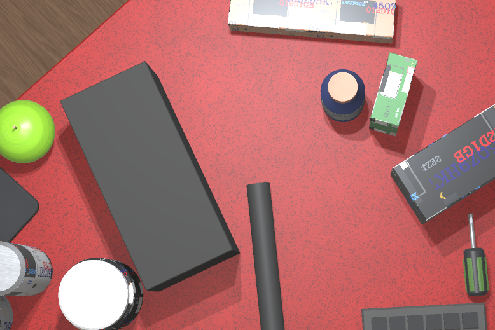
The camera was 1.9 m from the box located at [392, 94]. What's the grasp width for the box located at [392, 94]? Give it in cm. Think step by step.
Depth = 190.0 cm (as stated)
Opposite edges: (379, 90), (406, 98)
Apparent size = sqrt((406 - 379)^2 + (98 - 90)^2) = 28 px
Focal length ≈ 1380 px
Real size = depth * apparent size / focal length = 190.0 * 28 / 1380 = 3.9 cm
